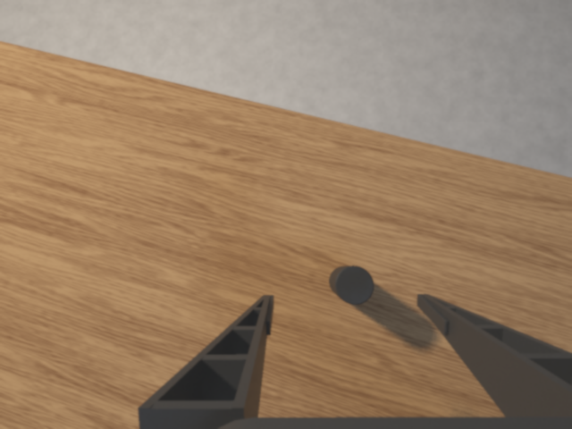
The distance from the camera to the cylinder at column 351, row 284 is 24.3 cm.
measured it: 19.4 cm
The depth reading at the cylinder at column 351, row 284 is 19.4 cm.
